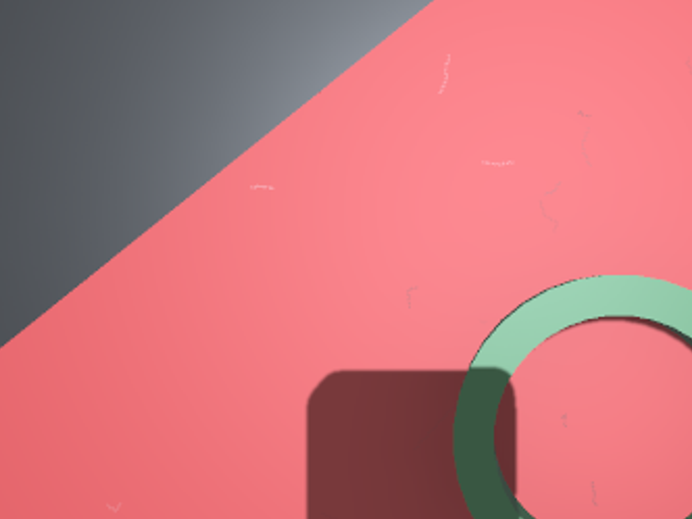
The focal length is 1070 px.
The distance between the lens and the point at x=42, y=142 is 367 mm.
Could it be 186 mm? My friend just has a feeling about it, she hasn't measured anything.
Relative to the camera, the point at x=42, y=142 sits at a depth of 367 mm.
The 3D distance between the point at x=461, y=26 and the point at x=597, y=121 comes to 54 mm.
